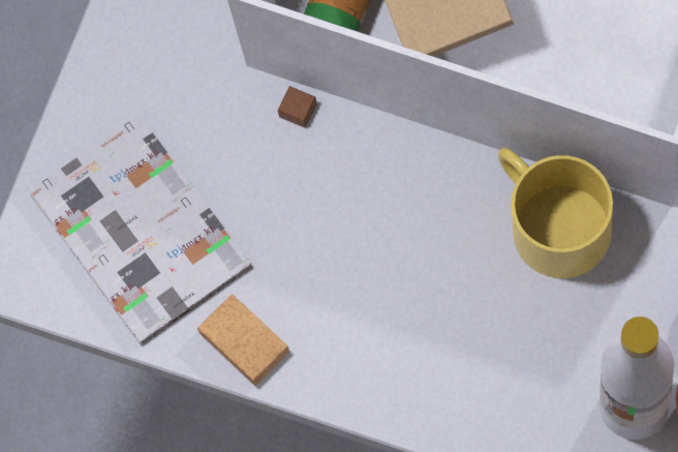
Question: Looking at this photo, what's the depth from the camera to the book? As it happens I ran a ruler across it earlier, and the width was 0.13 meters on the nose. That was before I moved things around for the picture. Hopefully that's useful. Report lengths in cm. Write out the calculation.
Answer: Actual size = 13.0 cm (given)
Edge pixels: (86, 268), (194, 189)
Size in pixels = sqrt((194 - 86)^2 + (268 - 189)^2) = 134 px
Focal length: about 3070 px
Distance from the camera = focal length * actual size / size in pixels = 3070 * 13.0 / 134 = 297.8 cm
